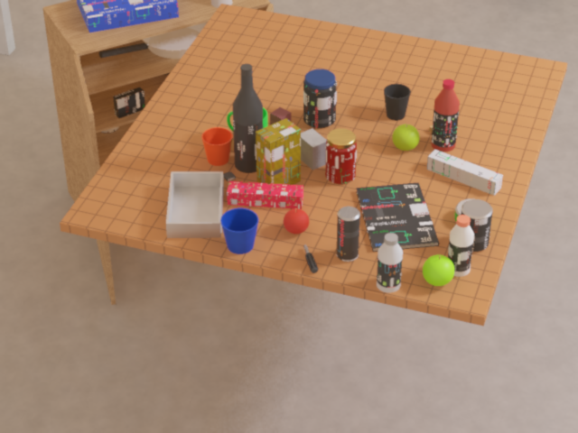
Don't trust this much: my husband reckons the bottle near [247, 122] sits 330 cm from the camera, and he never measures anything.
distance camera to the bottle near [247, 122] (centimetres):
335
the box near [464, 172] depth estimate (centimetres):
339
